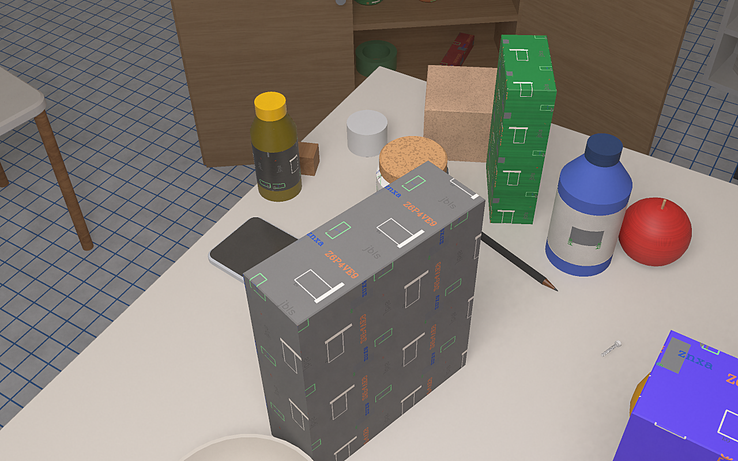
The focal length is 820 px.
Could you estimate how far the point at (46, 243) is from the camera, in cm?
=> 211
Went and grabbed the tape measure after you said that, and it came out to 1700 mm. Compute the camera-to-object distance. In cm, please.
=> 170
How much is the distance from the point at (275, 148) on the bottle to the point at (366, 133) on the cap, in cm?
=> 9.8
